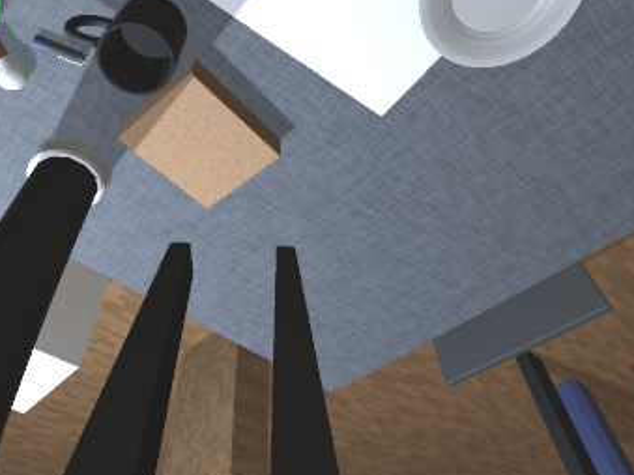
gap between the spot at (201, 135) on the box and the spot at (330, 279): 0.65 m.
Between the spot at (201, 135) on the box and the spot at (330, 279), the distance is 0.65 m.
